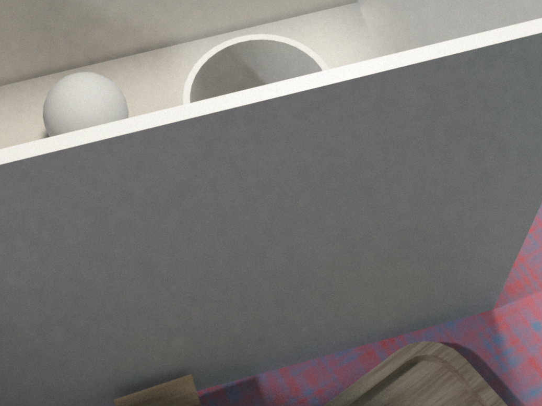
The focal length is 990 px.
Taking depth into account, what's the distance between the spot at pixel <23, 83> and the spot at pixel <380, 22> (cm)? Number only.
20
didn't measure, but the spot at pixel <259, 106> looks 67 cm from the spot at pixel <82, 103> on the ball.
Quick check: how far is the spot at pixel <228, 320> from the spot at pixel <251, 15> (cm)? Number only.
21
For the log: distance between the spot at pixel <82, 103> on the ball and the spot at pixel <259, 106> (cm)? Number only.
23
